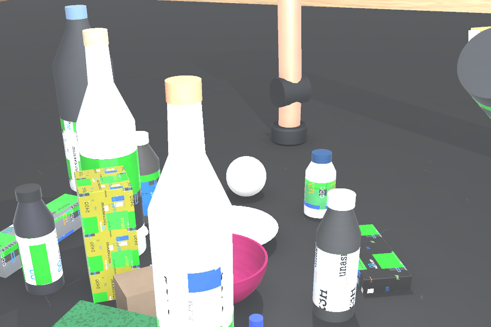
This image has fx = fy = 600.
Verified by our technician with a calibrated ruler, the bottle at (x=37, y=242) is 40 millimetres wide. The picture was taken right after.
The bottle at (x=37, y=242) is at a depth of 619 millimetres.
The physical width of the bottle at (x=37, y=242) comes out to 40 millimetres.
